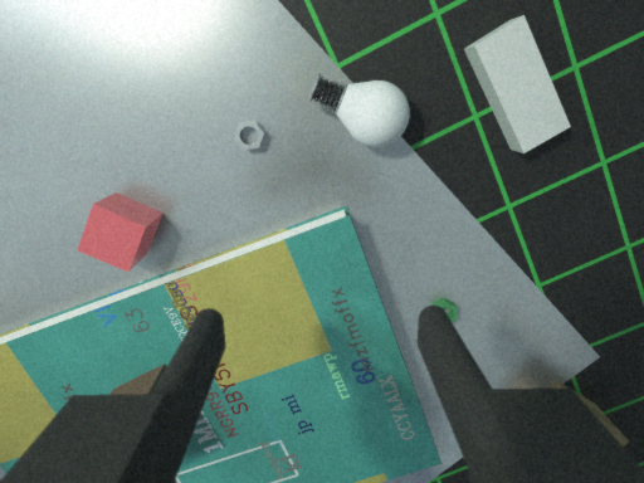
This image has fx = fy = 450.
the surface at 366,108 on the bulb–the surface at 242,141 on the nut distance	63 mm
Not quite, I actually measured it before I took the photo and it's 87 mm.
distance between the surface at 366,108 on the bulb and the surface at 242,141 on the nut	87 mm
